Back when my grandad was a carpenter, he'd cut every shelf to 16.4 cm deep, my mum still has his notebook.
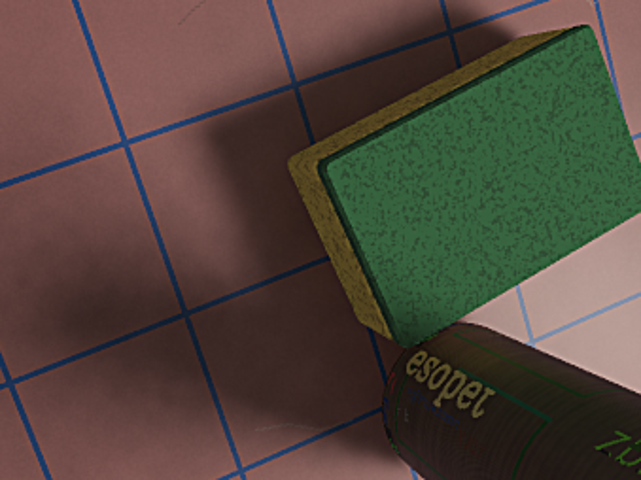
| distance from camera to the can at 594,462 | 17.7 cm |
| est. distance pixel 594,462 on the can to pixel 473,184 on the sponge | 8.3 cm |
